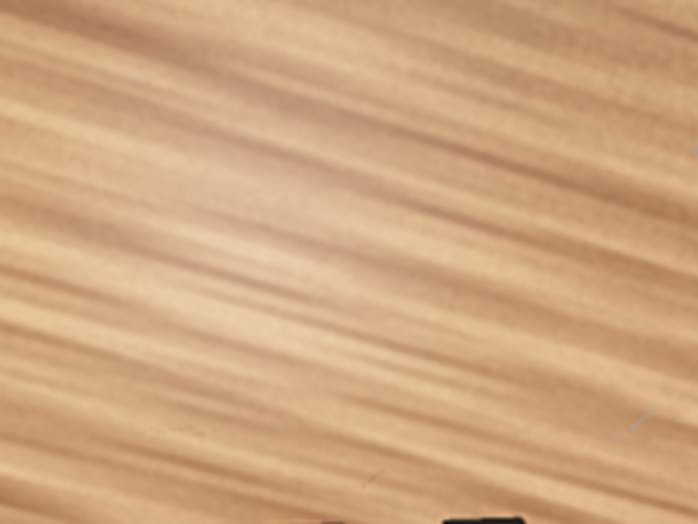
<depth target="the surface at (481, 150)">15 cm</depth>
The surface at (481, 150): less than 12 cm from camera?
No
